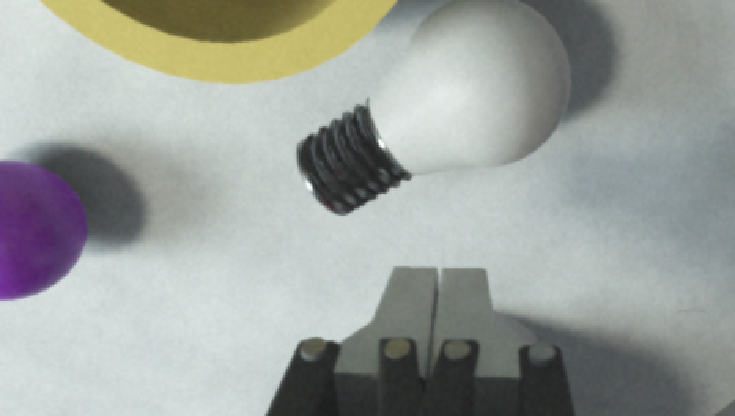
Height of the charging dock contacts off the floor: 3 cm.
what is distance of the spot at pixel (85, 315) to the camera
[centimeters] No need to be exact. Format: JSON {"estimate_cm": 27}
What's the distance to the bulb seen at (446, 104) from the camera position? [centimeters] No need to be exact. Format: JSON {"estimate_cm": 16}
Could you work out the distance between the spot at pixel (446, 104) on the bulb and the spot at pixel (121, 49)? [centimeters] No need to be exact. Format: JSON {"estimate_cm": 7}
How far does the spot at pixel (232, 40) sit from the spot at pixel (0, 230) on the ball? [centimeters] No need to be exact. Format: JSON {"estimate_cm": 9}
